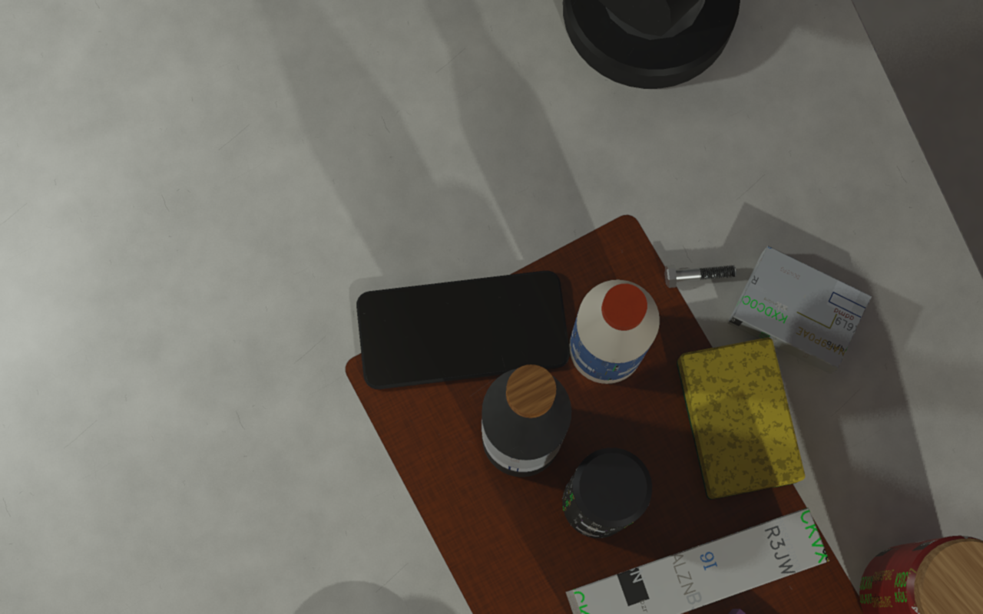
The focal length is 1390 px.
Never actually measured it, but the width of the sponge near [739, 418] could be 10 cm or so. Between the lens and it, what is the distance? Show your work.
True size ≈ 7.5 cm
Edge pixels: (691, 428), (788, 407)
Size in pixels = √((788 − 691)² + (428 − 407)²) = 99 px
Distance from the camera = focal length × true size ÷ size in pixels = 1390 × 7.5 ÷ 99 = 105.3 cm
